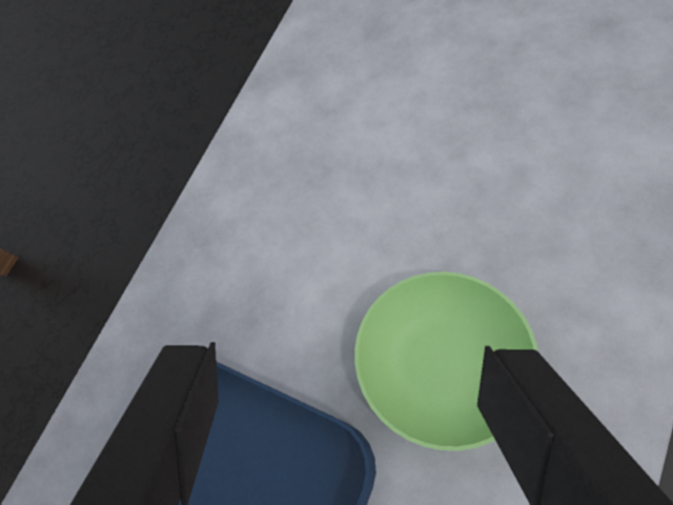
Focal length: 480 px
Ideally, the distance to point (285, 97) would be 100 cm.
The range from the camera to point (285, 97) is 57 cm.
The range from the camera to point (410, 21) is 58 cm.
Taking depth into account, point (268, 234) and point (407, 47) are 27 cm apart.
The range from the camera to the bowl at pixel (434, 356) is 42 cm.
